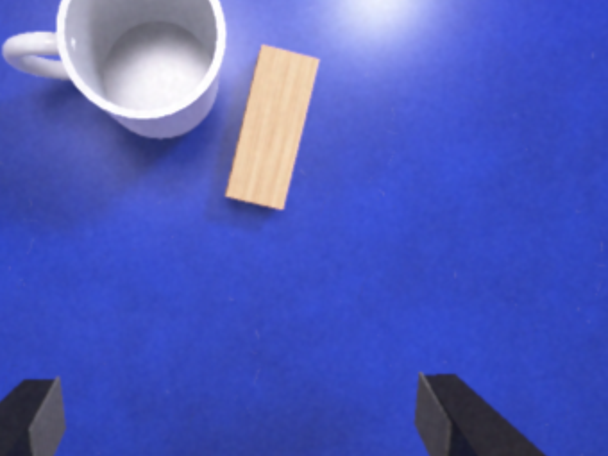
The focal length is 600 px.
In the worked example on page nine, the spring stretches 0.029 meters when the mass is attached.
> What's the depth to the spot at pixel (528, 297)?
Roughly 0.413 meters from the viewpoint.
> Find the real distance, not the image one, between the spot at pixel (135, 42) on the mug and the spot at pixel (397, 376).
It's about 0.271 meters.
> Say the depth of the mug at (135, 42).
It's 0.355 meters away.
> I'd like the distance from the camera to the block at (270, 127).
Close to 0.348 meters.
